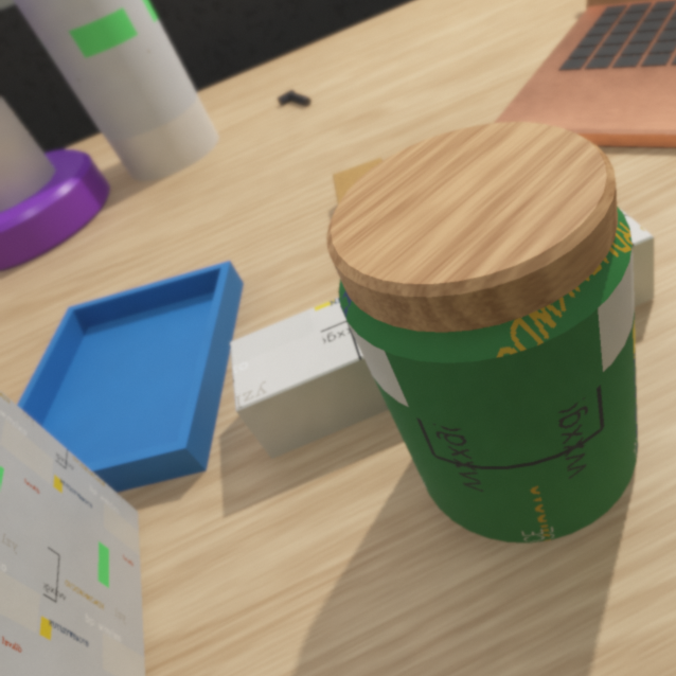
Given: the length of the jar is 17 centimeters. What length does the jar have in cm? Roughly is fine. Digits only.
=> 17
